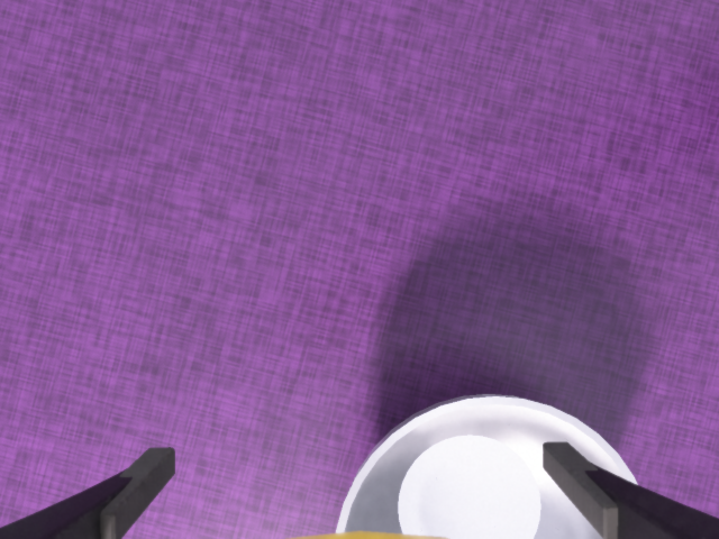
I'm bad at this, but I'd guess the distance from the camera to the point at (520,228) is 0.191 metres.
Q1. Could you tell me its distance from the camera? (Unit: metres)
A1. 0.213

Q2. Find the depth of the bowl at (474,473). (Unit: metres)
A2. 0.208

